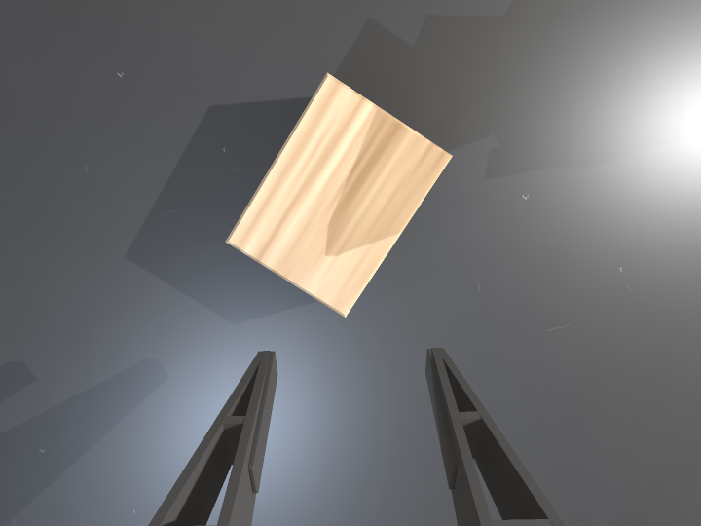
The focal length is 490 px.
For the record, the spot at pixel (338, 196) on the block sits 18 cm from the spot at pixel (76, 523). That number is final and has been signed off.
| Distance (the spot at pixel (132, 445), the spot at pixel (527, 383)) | 16 cm. |
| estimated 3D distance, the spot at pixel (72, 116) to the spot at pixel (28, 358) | 10 cm. |
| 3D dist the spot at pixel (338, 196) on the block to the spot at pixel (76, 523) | 18 cm. |
